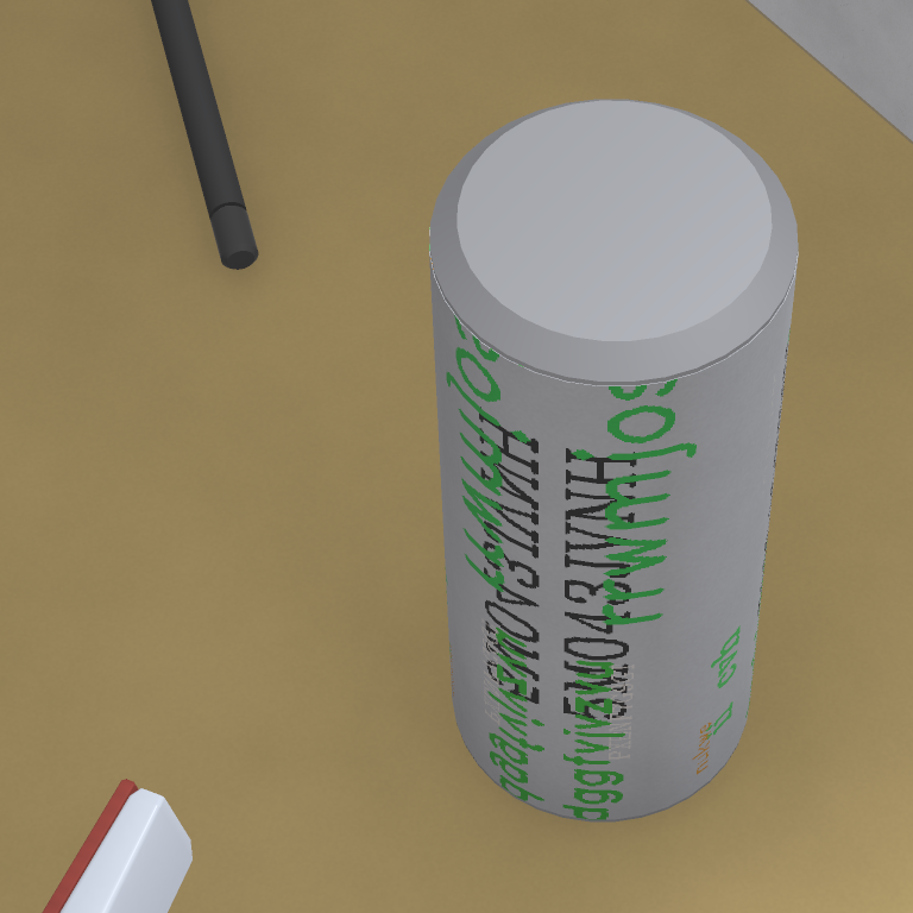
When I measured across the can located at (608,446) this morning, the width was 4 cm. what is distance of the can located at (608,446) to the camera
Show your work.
Real span ≈ 4.0 cm (as stated)
Edges: (440, 460), (775, 460)
Apparent span = 775 - 440 = 335 px
Focal length ≈ 2930 px
Depth = focal length * real span / apparent span = 2930 * 4.0 / 335 = 35.0 cm
